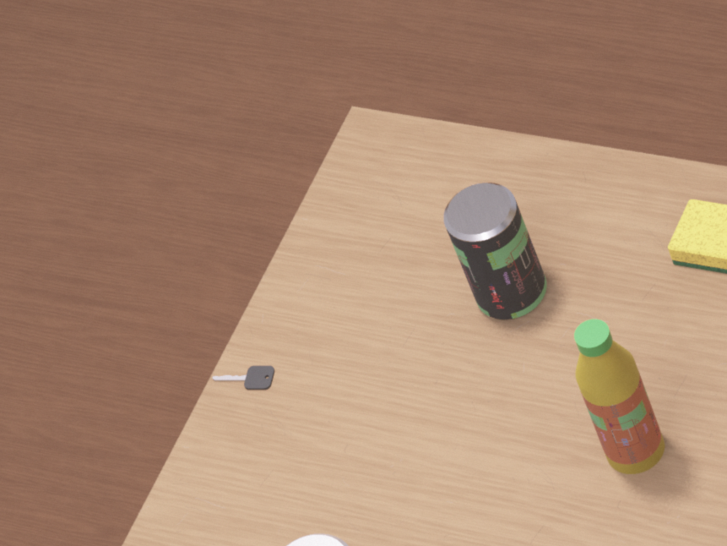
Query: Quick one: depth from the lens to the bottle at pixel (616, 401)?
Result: About 3.34 m.
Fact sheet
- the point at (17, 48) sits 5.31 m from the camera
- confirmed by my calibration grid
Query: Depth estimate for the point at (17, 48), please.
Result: 5.31 m.
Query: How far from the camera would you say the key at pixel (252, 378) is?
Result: About 3.6 m.
